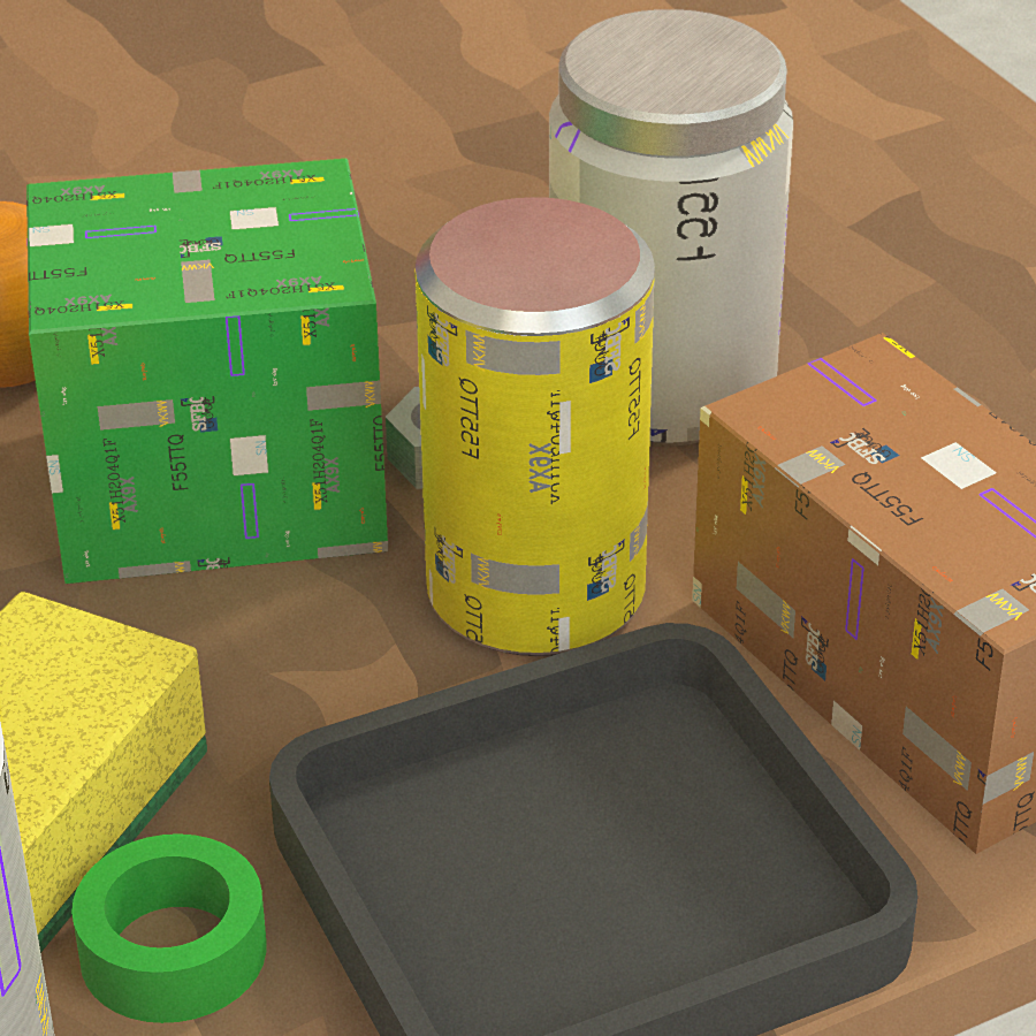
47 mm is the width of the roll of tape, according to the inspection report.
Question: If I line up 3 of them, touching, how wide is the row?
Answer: 141 mm

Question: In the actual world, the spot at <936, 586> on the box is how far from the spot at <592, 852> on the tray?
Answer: 118 mm

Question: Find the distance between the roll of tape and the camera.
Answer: 674 mm

